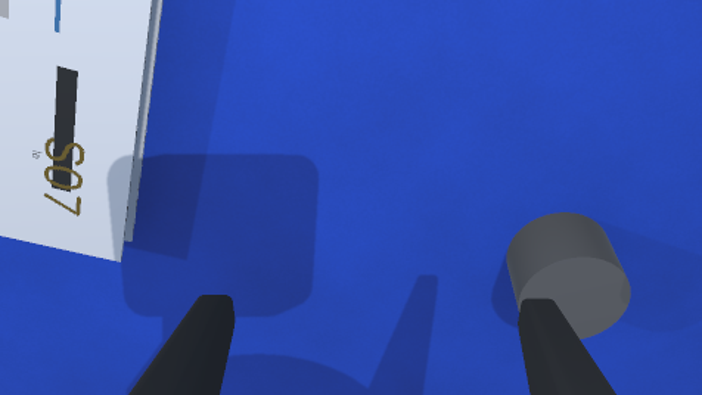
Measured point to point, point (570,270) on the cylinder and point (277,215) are 8.4 cm apart.
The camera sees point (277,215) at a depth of 19.1 cm.
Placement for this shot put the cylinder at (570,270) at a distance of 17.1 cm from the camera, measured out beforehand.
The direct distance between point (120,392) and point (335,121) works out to 13.3 cm.
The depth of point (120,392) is 23.6 cm.
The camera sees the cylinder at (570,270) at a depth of 17.1 cm.
